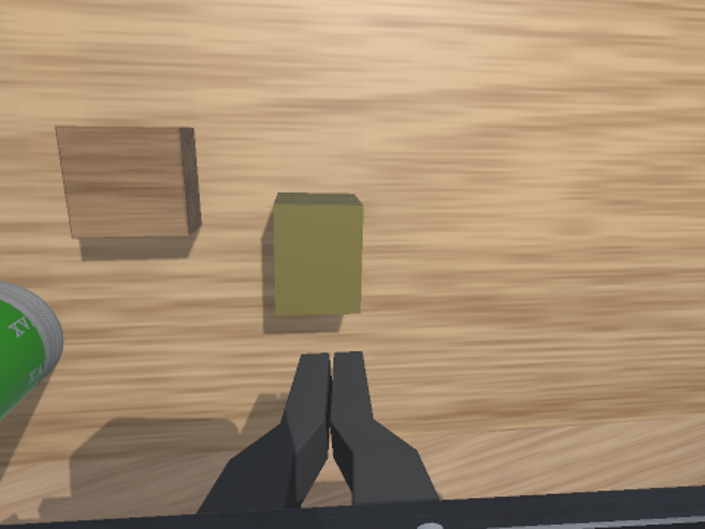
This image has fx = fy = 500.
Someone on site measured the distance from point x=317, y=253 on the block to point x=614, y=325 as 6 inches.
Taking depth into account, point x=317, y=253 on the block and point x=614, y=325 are 6 inches apart.
